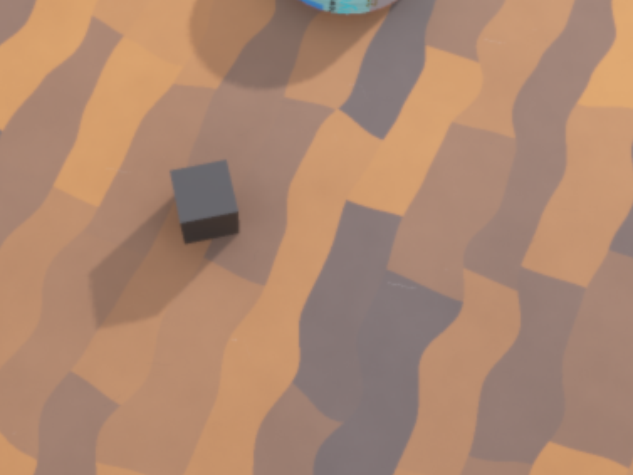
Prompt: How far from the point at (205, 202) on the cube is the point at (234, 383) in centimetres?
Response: Straight line: 8.4 centimeters.

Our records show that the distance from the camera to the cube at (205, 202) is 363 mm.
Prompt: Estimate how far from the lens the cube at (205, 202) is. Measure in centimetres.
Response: Depth: 36.3 centimeters.

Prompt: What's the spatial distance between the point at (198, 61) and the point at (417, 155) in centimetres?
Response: I get 12.7 centimeters.

